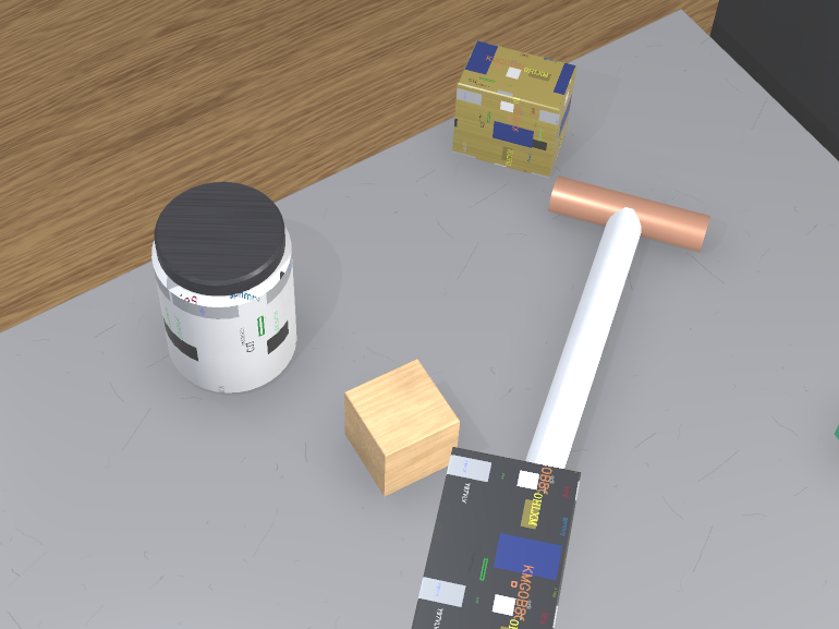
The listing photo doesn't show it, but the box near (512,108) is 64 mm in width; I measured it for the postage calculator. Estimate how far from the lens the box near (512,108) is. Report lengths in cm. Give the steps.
Physical size = 6.4 cm (your figure)
Edges: (457, 95), (566, 123)
Apparent size = √((566 - 457)² + (123 - 95)²) = 113 px
Focal length ≈ 1550 px
Depth = focal length × physical size / apparent size = 1550 × 6.4 / 113 = 87.8 cm
